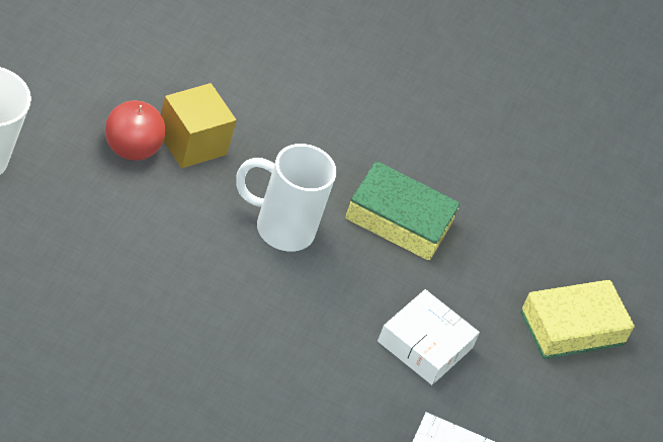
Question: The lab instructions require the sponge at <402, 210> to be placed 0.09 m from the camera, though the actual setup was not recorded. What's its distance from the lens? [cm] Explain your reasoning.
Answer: Physical size ≈ 7.5 cm
Endpoints: (387, 238), (416, 181)
Size in pixels = √((416 - 387)² + (238 - 181)²) = 64 px
Focal length ≈ 2130 px
Depth = focal length · physical size / size in pixels = 2130 · 7.5 / 64 = 249.6 cm
